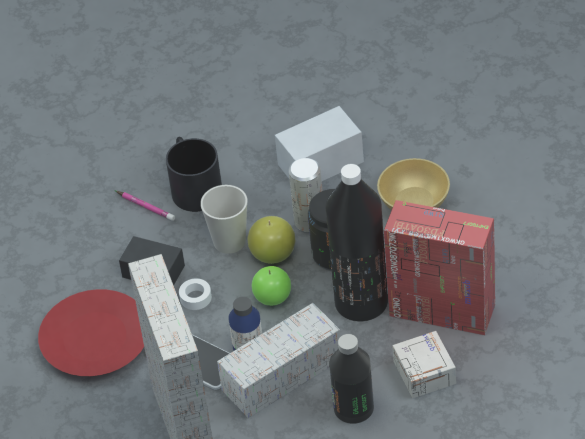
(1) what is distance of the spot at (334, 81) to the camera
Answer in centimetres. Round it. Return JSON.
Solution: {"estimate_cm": 413}
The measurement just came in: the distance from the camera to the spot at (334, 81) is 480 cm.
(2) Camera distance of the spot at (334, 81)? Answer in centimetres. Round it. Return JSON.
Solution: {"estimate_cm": 480}
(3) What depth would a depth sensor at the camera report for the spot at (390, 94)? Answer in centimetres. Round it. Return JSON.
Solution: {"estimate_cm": 476}
